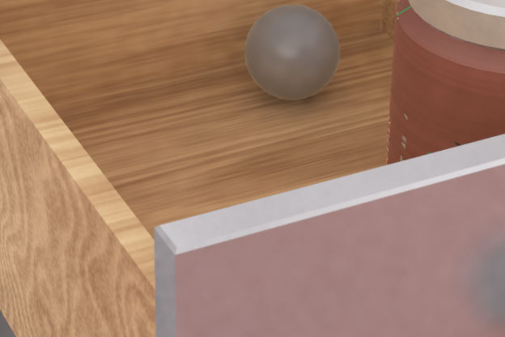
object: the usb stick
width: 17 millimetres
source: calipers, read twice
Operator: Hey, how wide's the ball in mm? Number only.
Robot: 39
